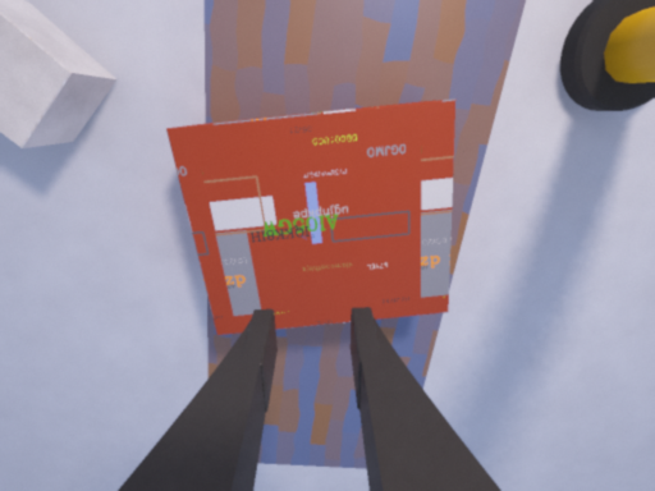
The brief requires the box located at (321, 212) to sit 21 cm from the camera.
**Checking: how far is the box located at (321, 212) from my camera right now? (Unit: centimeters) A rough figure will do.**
25 cm

